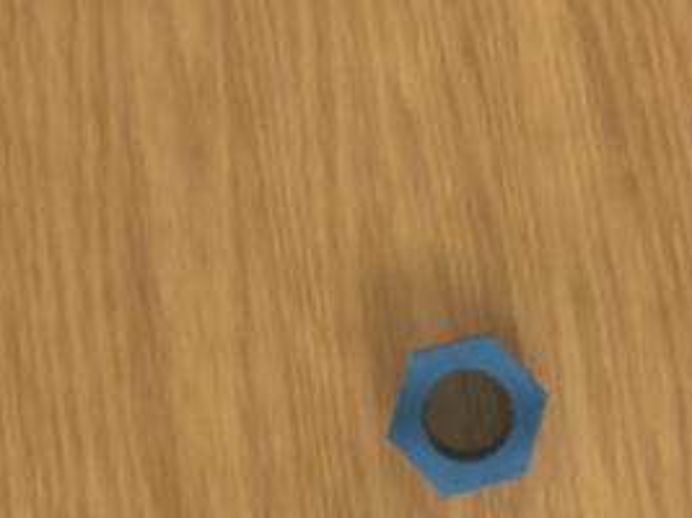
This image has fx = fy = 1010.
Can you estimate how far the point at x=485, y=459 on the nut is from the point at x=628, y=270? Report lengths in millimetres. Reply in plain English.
Estimated: 57 mm.
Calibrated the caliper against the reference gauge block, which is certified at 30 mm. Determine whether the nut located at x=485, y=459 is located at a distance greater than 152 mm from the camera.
Yes
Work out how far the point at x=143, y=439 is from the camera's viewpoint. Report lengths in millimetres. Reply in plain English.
Maybe 253 mm.
